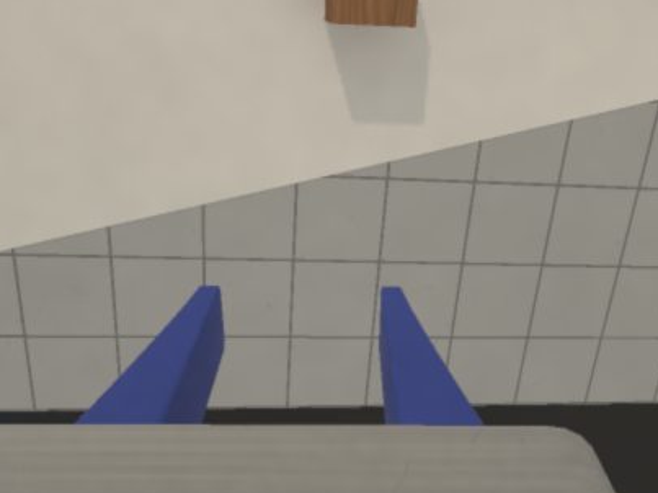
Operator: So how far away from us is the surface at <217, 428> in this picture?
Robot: The camera is 74 mm from the surface at <217, 428>.
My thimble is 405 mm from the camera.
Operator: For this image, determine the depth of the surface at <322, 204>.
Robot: 298 mm from the camera.
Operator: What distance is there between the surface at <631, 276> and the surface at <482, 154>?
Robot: About 110 mm.
